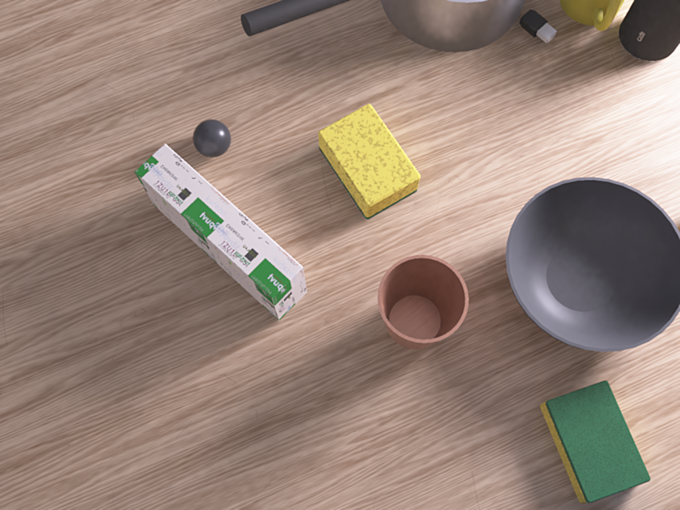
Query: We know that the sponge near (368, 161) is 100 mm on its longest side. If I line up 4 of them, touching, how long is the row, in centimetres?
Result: Going by the figure you gave, it's 40 cm.
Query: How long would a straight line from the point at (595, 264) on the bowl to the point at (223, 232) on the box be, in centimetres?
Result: It comes to 36.4 cm.
